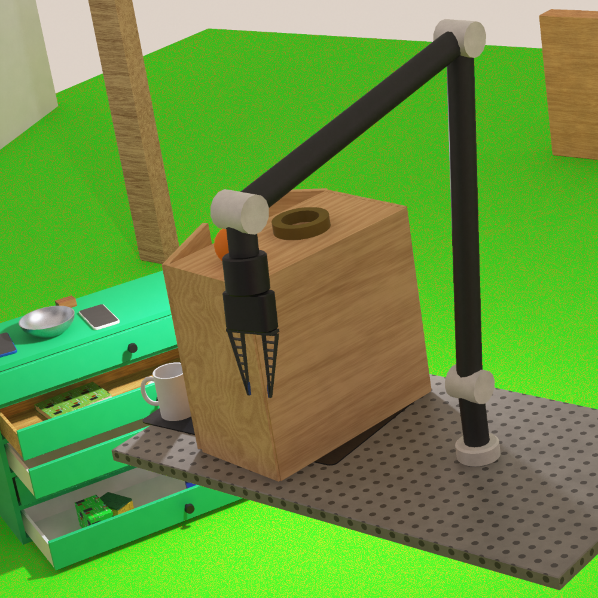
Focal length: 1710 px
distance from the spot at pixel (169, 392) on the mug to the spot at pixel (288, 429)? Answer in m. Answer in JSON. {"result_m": 0.39}
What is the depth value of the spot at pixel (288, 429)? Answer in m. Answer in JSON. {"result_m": 3.29}
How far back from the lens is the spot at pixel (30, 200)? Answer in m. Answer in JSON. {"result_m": 7.4}
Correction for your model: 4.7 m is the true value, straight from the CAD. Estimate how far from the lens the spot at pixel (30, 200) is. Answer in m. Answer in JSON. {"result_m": 4.7}
